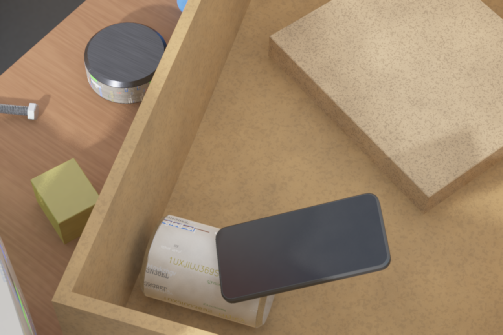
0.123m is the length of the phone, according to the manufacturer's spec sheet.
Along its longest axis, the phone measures 0.123m.
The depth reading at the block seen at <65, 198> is 0.81m.
